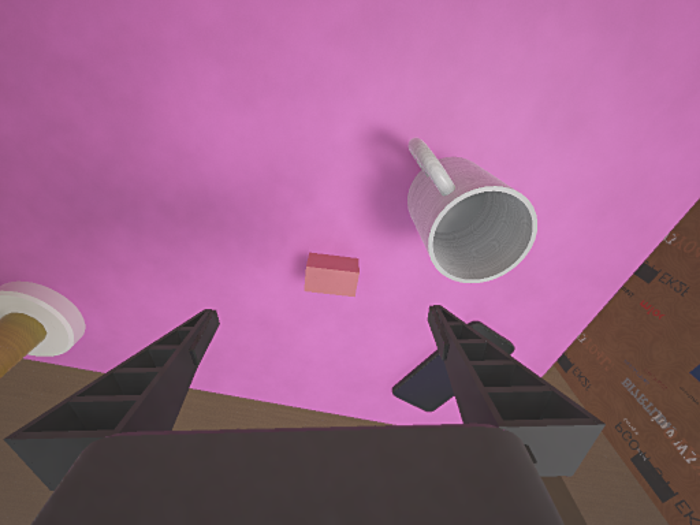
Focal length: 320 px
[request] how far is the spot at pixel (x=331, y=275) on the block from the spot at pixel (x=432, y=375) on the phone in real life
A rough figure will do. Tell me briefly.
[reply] approx 20 centimeters
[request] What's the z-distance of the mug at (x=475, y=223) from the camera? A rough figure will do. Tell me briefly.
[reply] 28 centimeters or so.
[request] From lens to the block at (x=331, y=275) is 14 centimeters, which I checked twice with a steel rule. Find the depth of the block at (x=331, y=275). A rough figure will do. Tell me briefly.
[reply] 14 centimeters from the camera.
